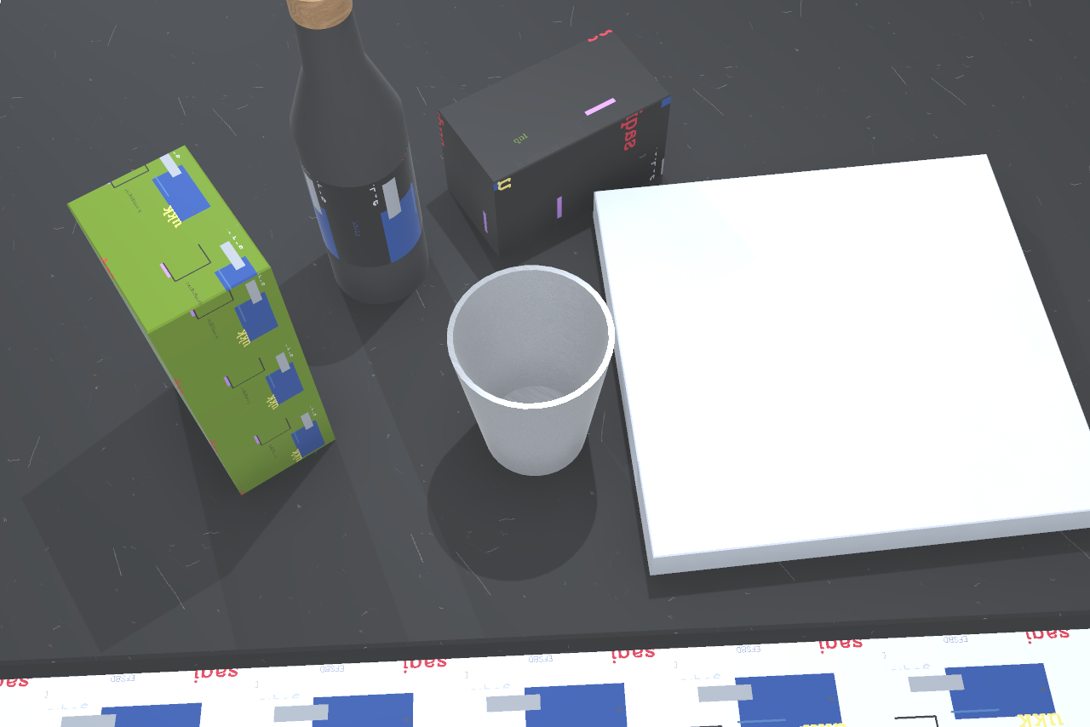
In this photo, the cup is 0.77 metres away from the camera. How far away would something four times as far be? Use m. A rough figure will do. 3.08 metres
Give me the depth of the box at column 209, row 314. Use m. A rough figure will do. 0.61 metres
